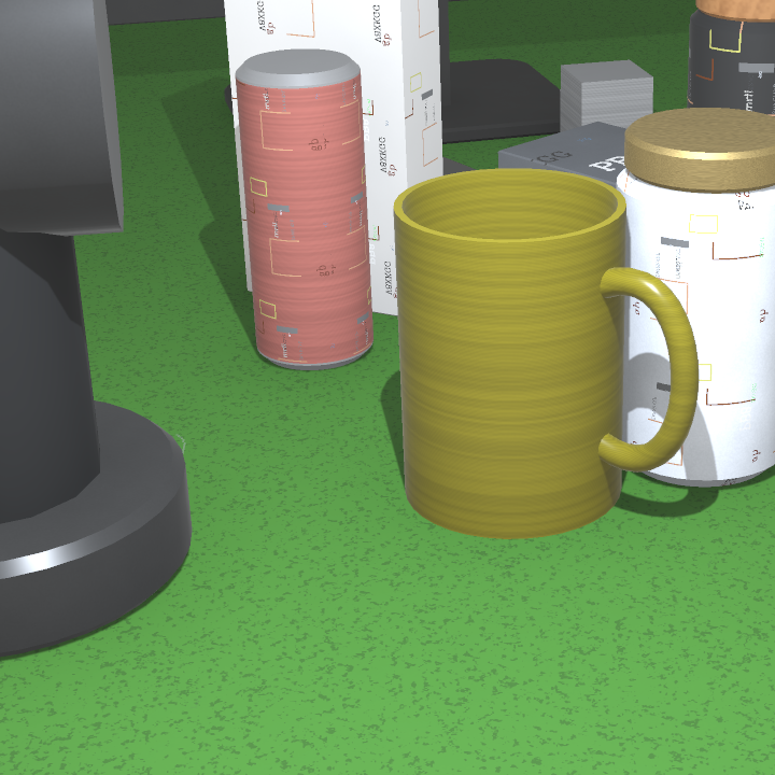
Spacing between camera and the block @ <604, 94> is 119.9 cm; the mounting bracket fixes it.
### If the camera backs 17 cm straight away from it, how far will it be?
136.9 cm.

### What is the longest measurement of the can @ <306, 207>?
16 cm.

